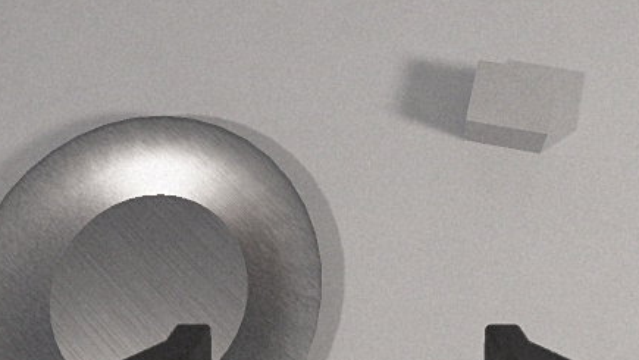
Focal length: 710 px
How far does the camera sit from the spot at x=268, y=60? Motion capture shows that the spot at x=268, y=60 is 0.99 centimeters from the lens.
0.99 centimeters can't be right. It looks like about 41.1 centimeters.
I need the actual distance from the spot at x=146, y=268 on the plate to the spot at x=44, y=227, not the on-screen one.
About 6.1 centimeters
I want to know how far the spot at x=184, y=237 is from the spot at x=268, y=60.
About 11.2 centimeters
